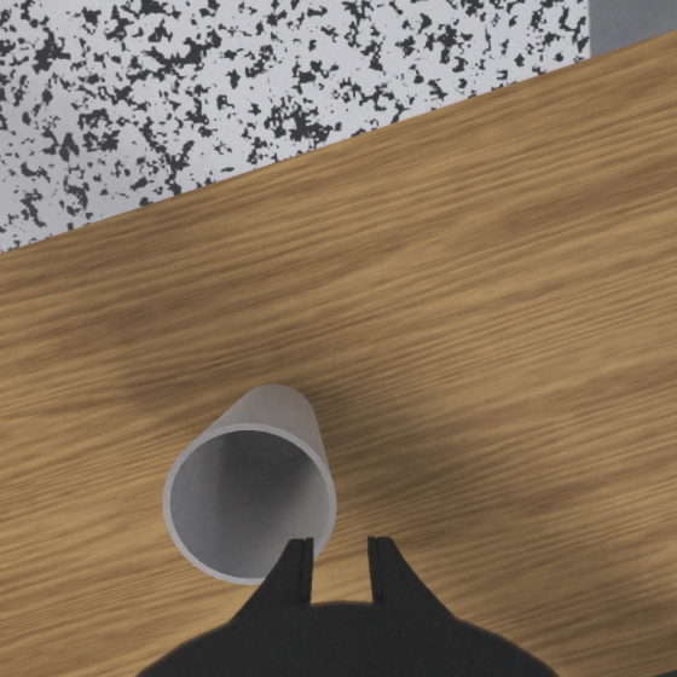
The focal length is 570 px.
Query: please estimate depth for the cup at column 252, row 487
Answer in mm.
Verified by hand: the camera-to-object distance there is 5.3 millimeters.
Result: About 308 millimeters, going by the photo. Is 5.3 millimeters a typo?
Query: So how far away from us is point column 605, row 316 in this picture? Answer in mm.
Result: 327 millimeters
